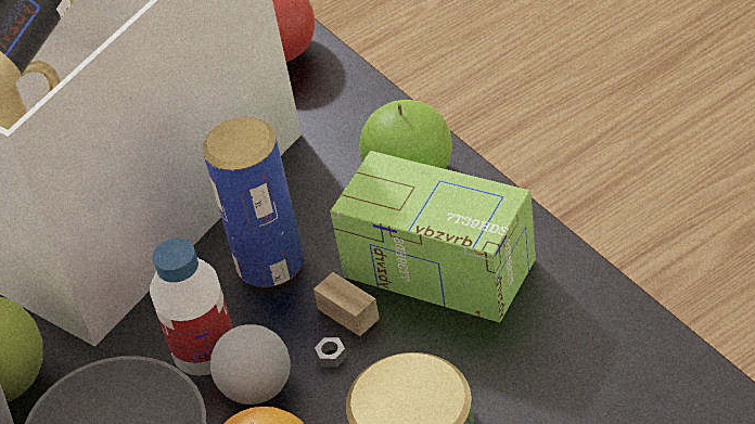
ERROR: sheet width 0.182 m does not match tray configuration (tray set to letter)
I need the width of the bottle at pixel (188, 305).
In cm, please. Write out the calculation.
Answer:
Depth ≈ 110.6 cm
Endpoints: (159, 317), (222, 294)
Size in pixels = √((222 - 159)² + (317 - 294)²) = 67 px
Focal length ≈ 1570 px
Physical size = depth · size in pixels / focal length = 110.6 · 67 / 1570 = 4.7 cm
